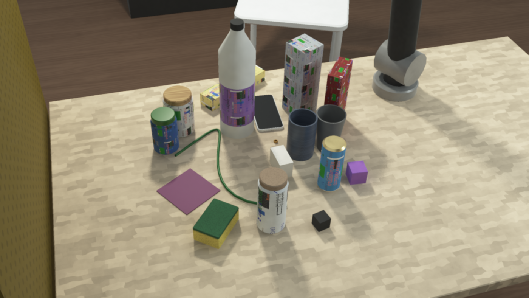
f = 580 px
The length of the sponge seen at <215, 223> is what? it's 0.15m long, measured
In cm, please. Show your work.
Actual span ≈ 15.0 cm (from the question)
There's nothing to calculate: the length is 15.0 cm.
